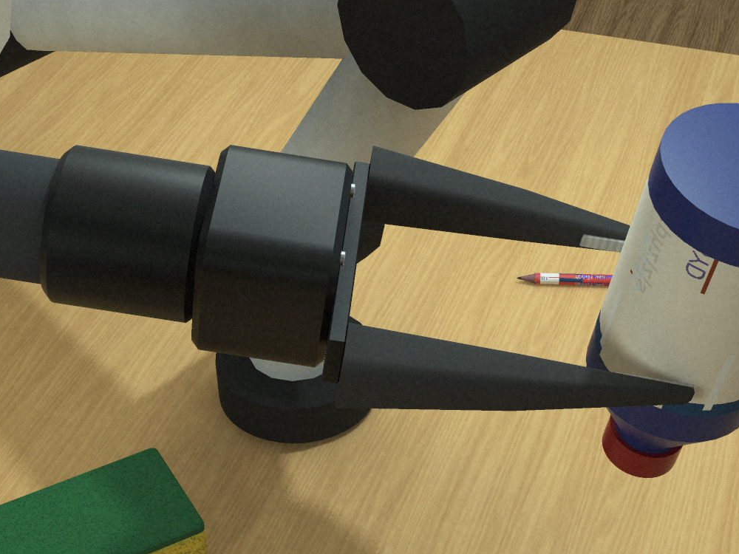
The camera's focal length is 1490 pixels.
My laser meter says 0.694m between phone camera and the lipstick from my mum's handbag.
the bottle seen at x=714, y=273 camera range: 0.471m
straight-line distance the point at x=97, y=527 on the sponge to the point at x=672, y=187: 0.425m
